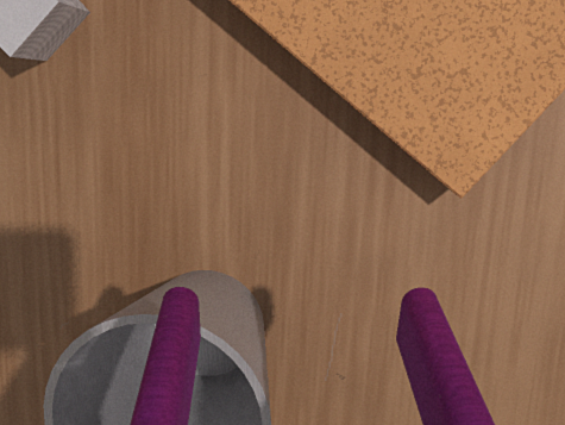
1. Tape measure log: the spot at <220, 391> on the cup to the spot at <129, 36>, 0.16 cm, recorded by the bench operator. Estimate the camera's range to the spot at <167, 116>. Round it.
0.25 metres
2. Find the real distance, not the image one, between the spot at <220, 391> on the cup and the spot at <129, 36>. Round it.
I think there's been a mix-up: it looks like 0.16 metres, not 0.16 cm.
